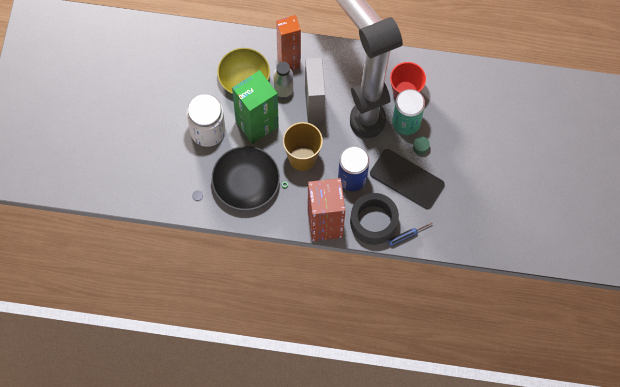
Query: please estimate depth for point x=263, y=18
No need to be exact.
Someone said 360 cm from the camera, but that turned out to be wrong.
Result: In camera coordinates, point x=263, y=18 has a depth of 436 cm.
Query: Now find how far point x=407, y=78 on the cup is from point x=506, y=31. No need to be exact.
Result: Going straight from point x=407, y=78 on the cup to point x=506, y=31 covers 113 cm.
